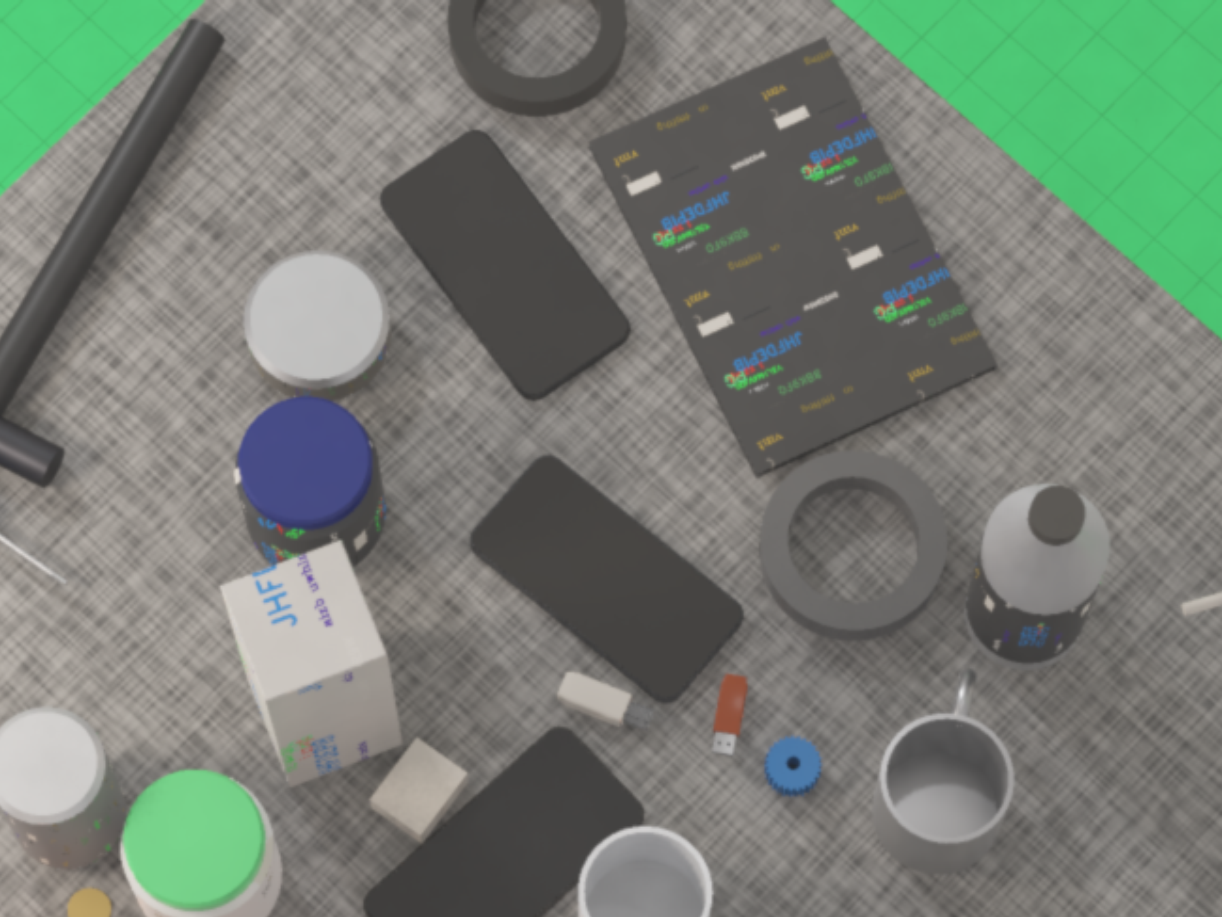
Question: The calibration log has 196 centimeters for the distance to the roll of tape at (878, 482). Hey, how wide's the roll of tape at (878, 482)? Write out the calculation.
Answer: Depth = 196.0 cm (as stated)
Opposite edges: (759, 546), (946, 546)
Span in the image = 946 - 759 = 187 px
Focal length ≈ 4500 px
Real span = depth * span in the image / focal length = 196.0 * 187 / 4500 = 8.1 cm
